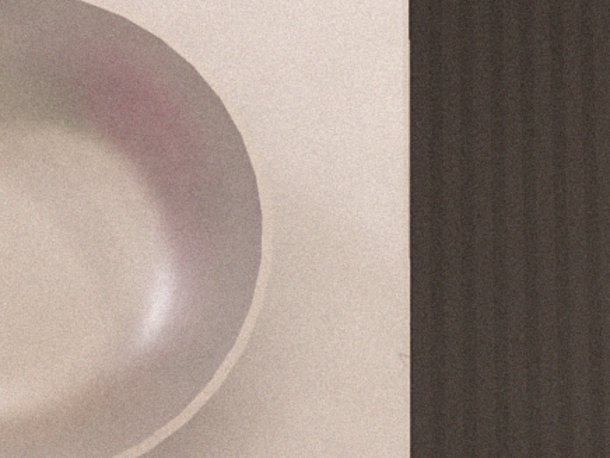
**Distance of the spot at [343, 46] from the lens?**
84 centimetres

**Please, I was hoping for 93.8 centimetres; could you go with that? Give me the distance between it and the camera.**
84 centimetres

